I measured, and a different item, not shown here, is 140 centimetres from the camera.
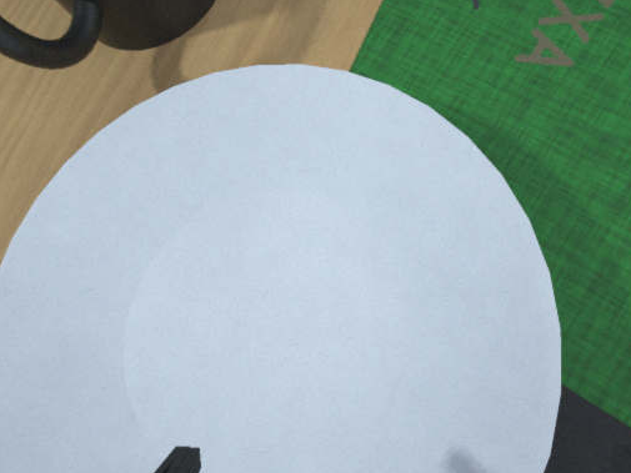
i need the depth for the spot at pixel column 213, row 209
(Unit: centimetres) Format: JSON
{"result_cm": 18}

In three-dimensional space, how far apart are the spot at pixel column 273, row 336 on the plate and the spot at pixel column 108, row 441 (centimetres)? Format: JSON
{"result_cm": 6.3}

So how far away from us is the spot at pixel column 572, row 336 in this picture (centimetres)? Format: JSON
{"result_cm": 14.5}

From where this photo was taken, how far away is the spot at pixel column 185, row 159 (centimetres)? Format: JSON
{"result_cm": 17.8}

